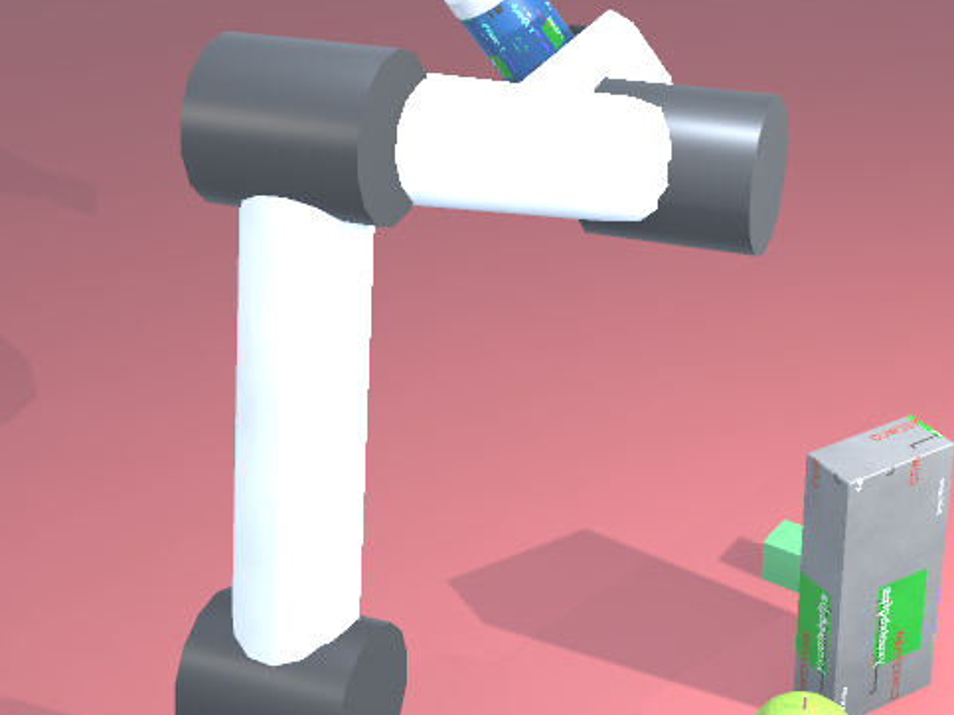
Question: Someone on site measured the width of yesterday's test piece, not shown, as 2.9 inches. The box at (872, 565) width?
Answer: approximately 3.8 inches

